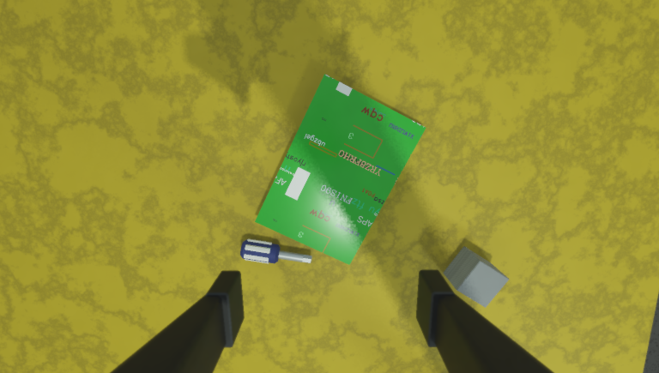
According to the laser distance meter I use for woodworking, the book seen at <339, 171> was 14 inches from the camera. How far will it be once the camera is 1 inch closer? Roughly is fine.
13 inches

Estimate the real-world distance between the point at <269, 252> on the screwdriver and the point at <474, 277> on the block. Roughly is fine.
9 inches

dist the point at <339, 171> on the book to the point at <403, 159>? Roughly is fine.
3 inches

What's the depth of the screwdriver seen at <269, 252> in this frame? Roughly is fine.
14 inches

